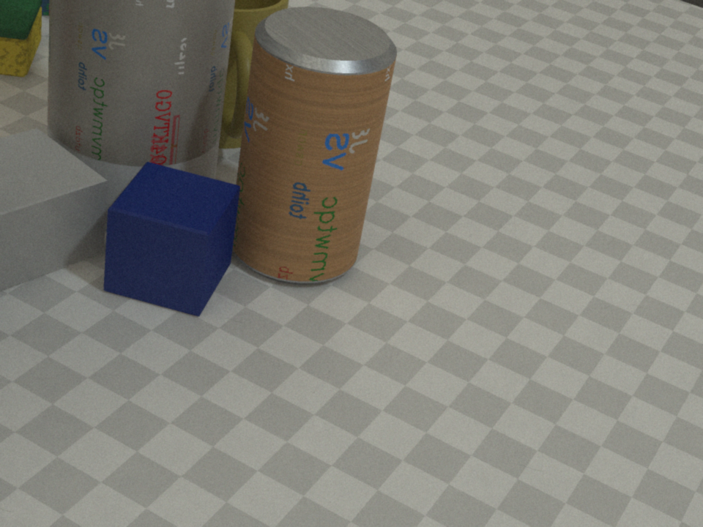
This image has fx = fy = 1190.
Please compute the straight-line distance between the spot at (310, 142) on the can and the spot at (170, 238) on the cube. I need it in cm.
7.6
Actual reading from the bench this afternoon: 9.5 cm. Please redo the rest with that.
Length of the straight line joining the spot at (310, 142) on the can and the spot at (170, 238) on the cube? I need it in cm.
9.5
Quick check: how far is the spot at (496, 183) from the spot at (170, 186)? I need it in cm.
28.3
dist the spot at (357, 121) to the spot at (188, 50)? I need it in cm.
10.9
